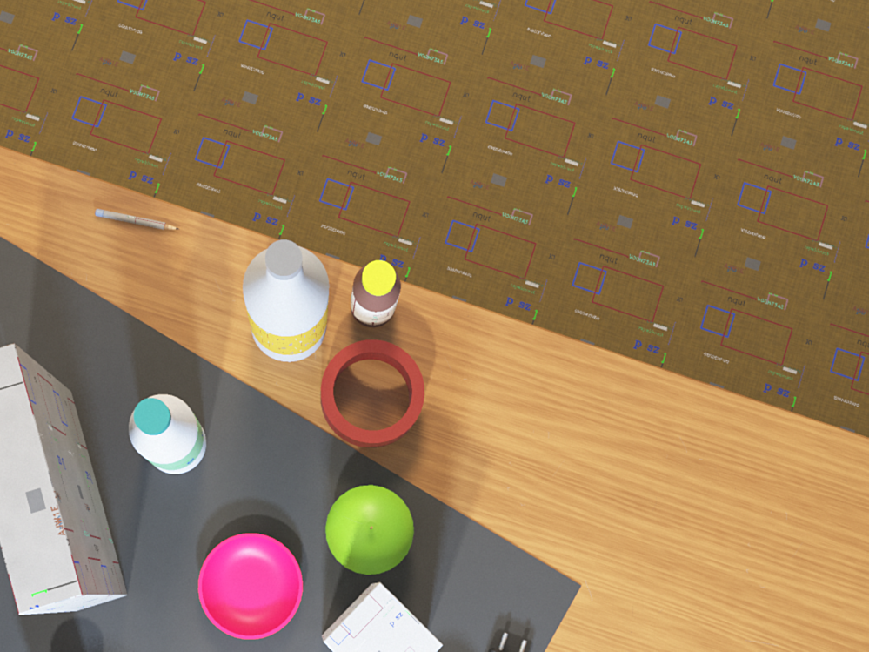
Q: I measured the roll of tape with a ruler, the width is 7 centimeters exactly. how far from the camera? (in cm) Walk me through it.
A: True size = 7.0 cm (from the question)
Opposite edges: (320, 393), (424, 393)
Apparent size = 424 - 320 = 104 px
Focal length ≈ 1510 px
Depth = focal length · true size / apparent size = 1510 · 7.0 / 104 = 101.6 cm
